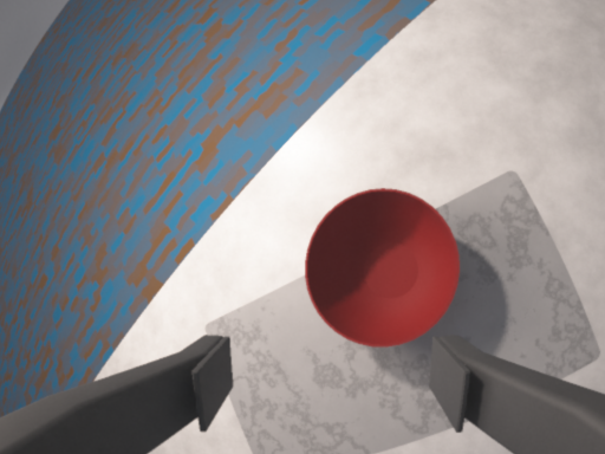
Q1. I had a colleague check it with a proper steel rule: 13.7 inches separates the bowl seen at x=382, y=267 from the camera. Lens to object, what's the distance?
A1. 13.7 inches

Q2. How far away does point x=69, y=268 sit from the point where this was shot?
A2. 56.9 inches

